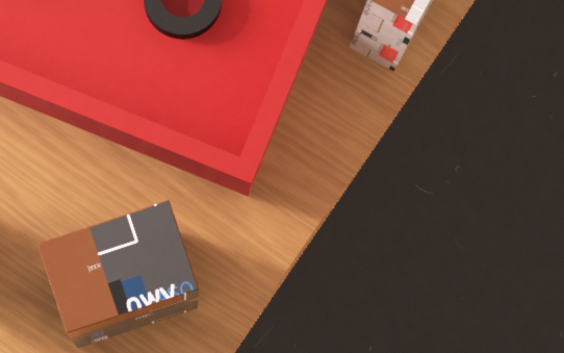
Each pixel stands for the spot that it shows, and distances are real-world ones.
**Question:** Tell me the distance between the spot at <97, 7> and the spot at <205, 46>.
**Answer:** Around 0.08 m.

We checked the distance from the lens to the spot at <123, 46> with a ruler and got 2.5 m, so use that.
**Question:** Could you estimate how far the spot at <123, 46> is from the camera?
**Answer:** Based on your figure, 2.5 m.

